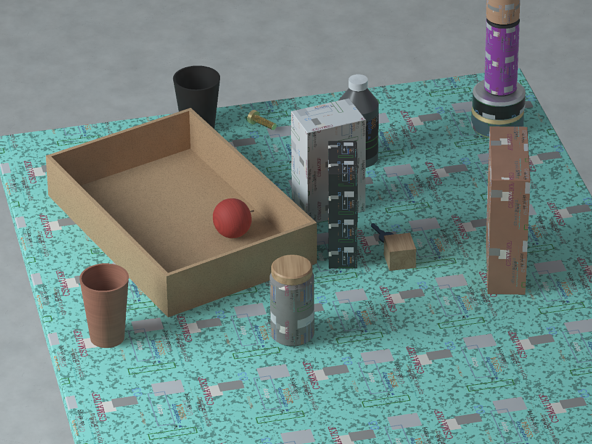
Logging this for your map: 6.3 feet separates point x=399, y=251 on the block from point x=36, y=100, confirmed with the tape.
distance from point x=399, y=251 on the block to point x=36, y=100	6.3 feet
